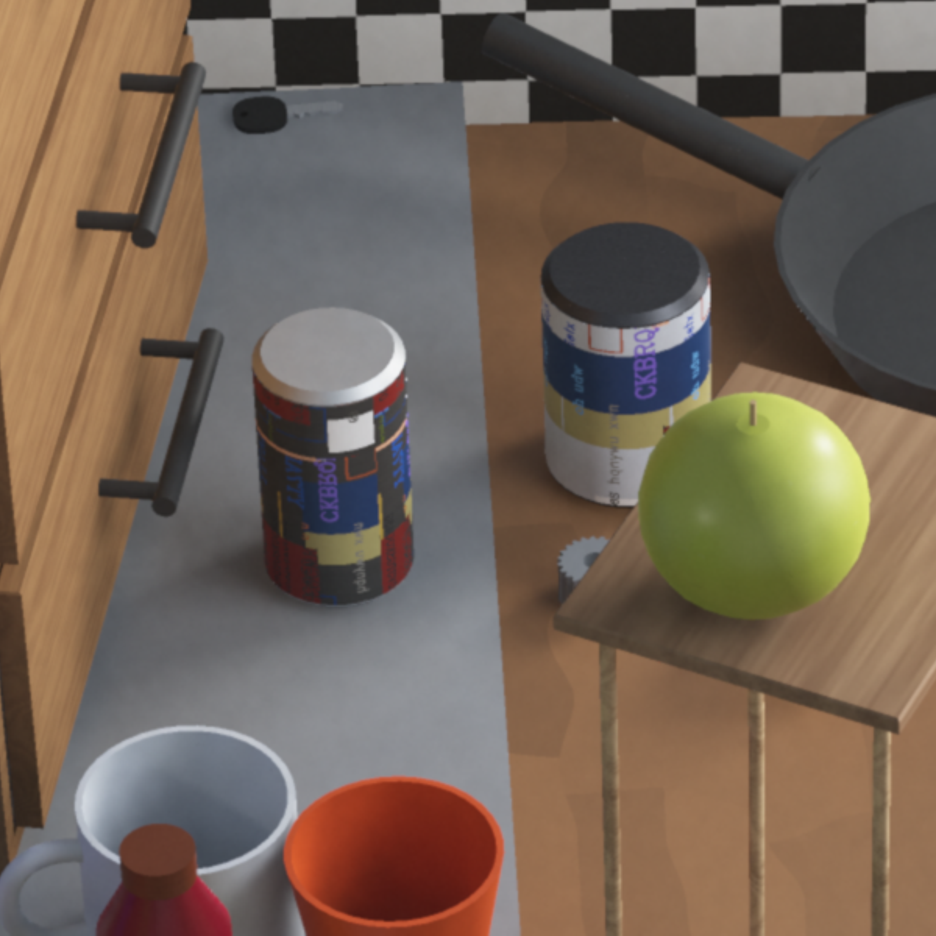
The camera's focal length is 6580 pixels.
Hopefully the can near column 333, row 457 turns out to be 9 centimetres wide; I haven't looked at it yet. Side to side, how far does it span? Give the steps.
Depth ≈ 284.5 cm
Edges: (257, 461), (409, 454)
Size in pixels = sqrt((409 - 257)^2 + (461 - 454)^2) = 152 px
Real size = depth * size in pixels / focal length = 284.5 * 152 / 6580 = 6.6 cm
